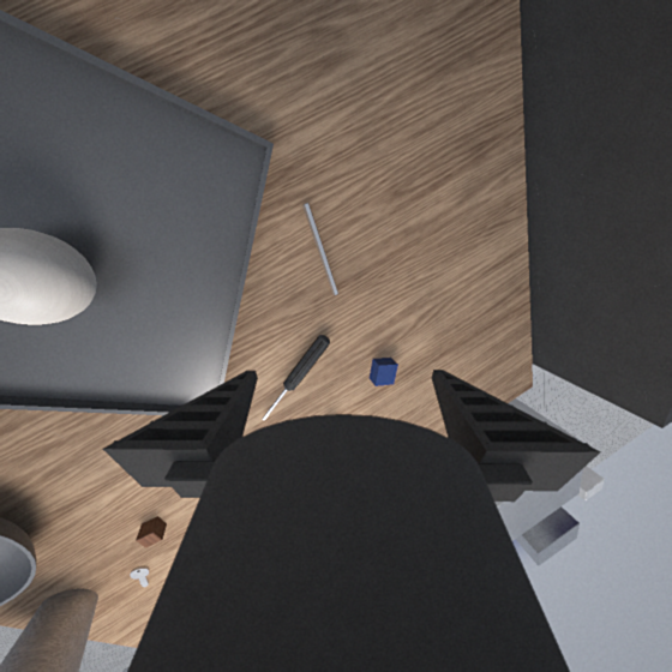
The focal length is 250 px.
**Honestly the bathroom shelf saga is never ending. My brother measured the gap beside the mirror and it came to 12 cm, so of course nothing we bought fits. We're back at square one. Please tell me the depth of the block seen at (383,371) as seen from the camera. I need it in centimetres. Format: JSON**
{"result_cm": 28.9}

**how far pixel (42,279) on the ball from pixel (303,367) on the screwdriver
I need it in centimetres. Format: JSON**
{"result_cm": 18.7}

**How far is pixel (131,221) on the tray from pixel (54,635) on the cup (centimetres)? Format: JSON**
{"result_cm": 43.4}

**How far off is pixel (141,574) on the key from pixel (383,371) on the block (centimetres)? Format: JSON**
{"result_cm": 40.5}

